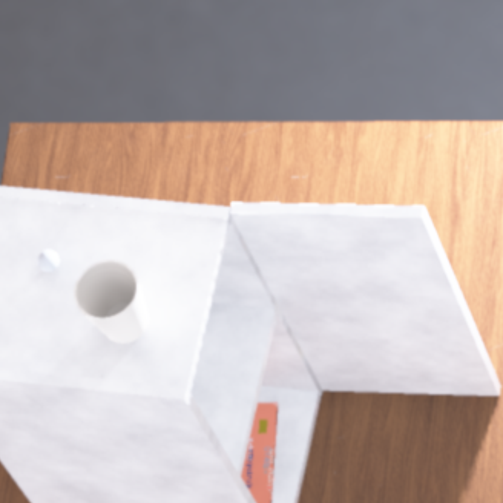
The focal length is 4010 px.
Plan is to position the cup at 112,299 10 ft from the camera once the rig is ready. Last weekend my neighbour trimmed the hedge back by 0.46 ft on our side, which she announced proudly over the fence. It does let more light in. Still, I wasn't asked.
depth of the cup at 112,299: 15 ft.
